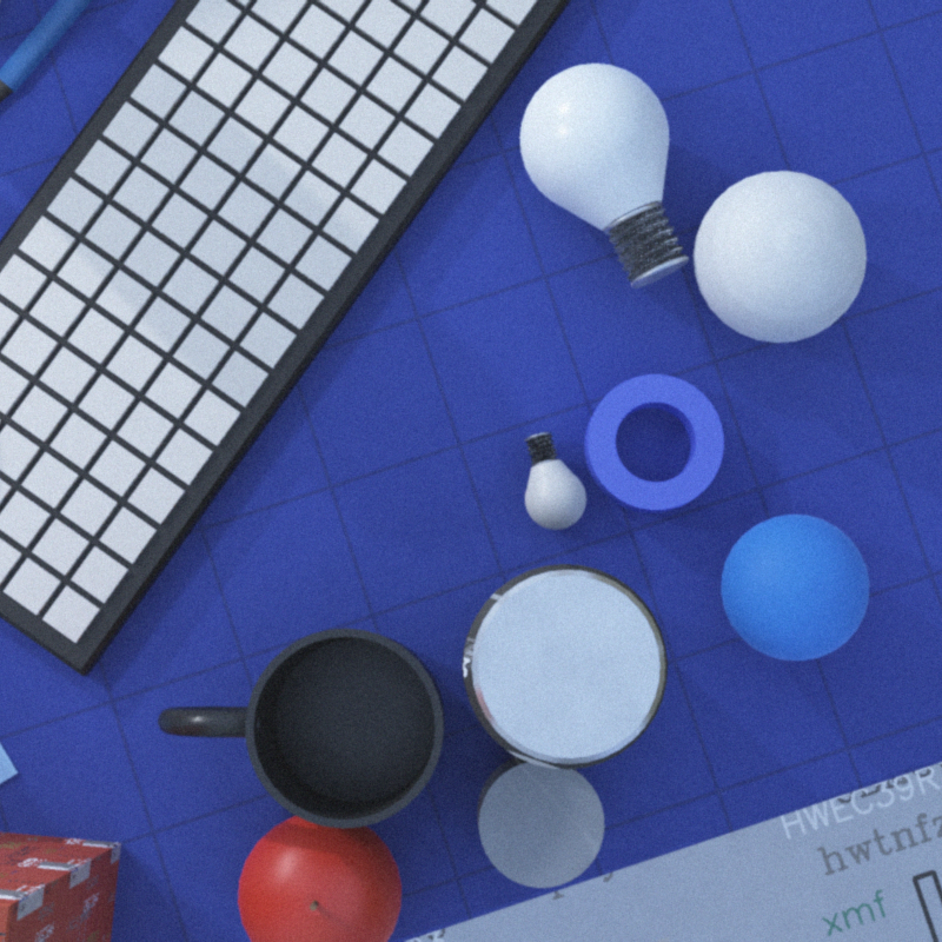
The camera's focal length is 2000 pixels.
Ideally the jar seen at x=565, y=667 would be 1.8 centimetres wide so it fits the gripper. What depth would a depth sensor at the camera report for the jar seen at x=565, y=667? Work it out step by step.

Real span ≈ 6.8 cm
Opposite edges: (493, 594), (637, 738)
Span in pixels = √((637 - 493)² + (738 - 594)²) = 204 px
Distance from the camera = focal length × real span / span in pixels = 2000 × 6.8 / 204 = 66.7 cm
